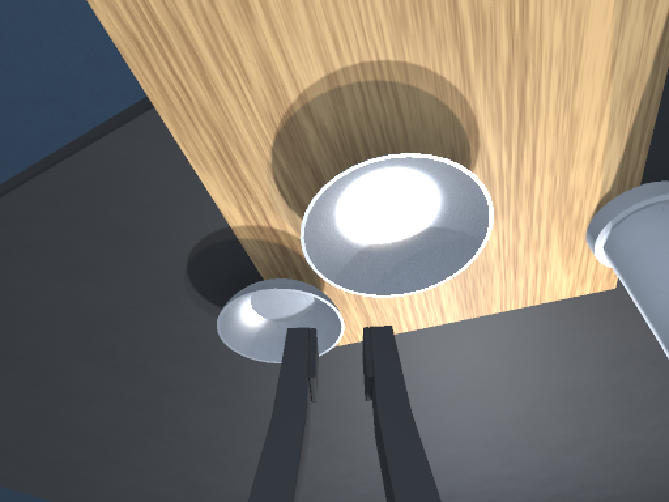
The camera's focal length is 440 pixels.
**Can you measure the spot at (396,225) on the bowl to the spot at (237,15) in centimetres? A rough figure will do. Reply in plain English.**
approx 21 centimeters

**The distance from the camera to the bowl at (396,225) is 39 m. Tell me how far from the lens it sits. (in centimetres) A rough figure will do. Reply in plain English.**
Roughly 39 centimeters. The 39 m figure must have the wrong number or unit.

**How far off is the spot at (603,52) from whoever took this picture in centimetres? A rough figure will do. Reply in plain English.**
The camera is 29 centimeters from the spot at (603,52).

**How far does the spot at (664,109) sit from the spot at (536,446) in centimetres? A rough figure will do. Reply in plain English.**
Approximately 65 centimeters.

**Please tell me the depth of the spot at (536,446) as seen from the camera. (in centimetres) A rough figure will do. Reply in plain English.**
78 centimeters, roughly.

